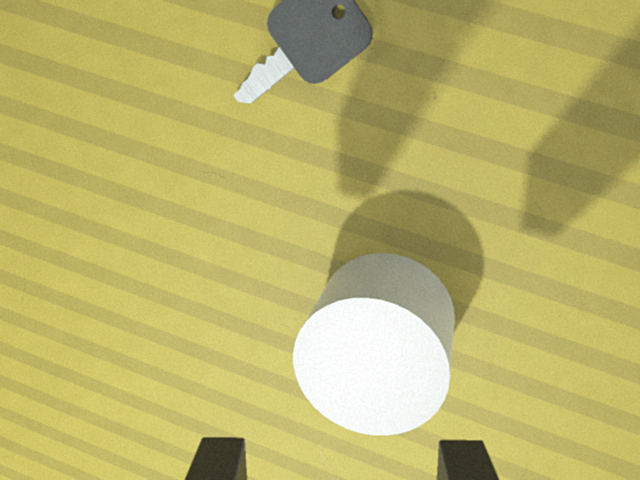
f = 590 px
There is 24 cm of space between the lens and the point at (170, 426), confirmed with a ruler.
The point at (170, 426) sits 24 cm from the camera.
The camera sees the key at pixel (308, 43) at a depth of 17 cm.
